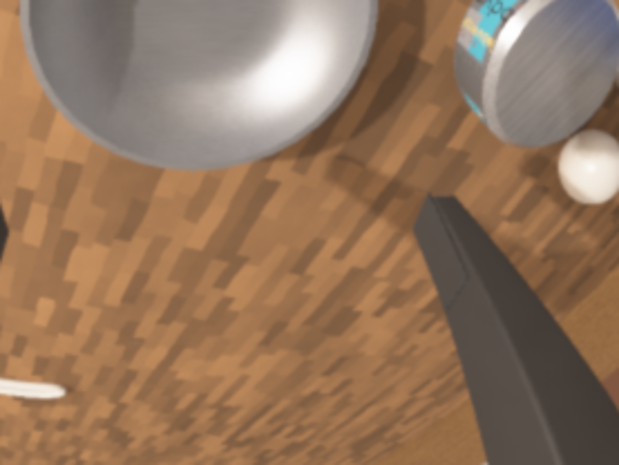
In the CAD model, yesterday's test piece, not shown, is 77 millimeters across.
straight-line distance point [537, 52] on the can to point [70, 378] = 363 millimeters
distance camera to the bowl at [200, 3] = 175 millimeters
